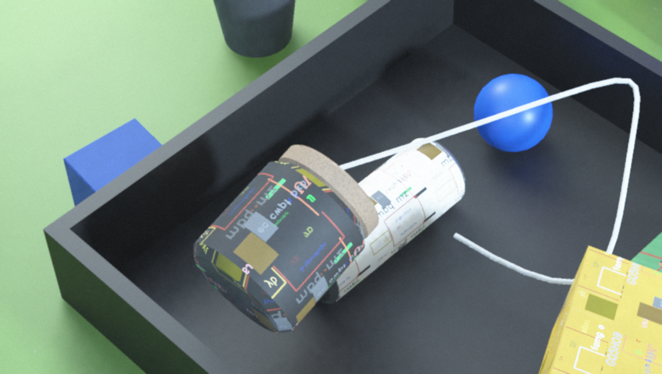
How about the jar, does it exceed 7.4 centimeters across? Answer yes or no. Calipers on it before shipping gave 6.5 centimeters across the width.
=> No.
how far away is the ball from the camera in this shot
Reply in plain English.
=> The ball is at a depth of 87.1 centimeters.
